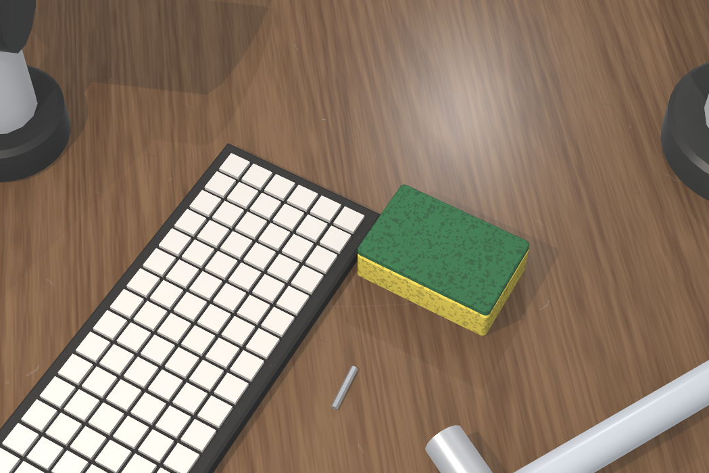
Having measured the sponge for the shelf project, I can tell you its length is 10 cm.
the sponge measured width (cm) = 6.9
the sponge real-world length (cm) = 10
